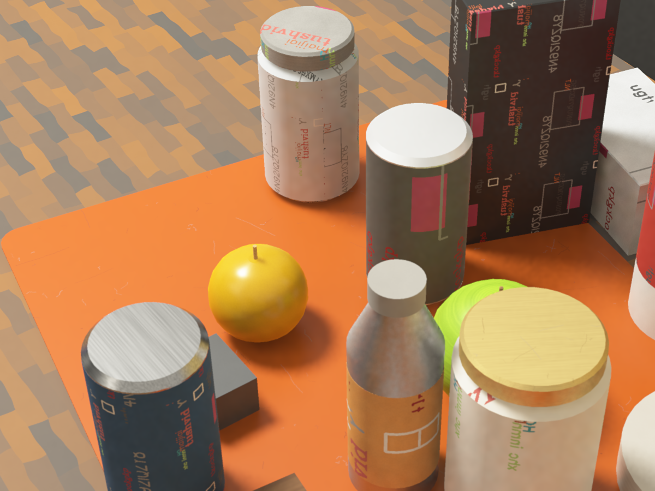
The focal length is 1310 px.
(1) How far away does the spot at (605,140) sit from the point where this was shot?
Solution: 90 cm
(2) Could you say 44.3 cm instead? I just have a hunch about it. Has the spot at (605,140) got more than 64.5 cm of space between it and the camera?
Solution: yes
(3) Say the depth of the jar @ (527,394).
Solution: 63.5 cm
